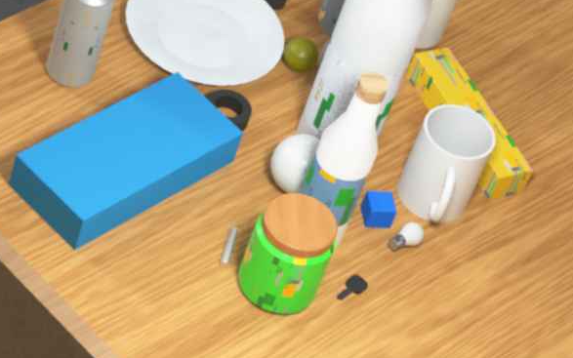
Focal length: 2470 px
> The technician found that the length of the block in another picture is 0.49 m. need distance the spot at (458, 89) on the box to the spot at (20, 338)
Roughly 0.72 m in a straight line.
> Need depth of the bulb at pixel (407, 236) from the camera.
Its depth is about 2.65 m.
